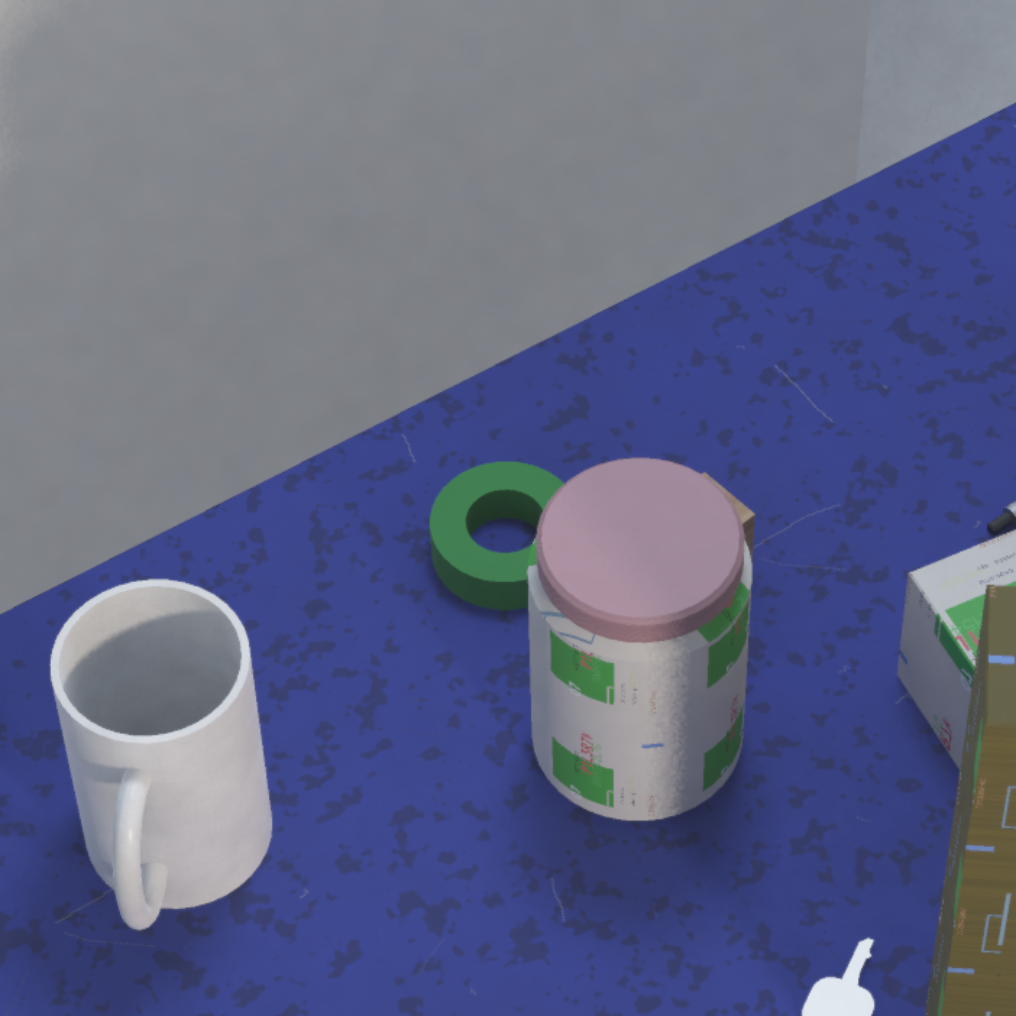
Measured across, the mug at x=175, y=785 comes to 0.07 m.
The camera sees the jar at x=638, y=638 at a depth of 1.31 m.
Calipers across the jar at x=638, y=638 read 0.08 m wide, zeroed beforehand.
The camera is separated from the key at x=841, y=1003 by 1.37 m.
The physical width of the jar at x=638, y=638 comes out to 0.08 m.
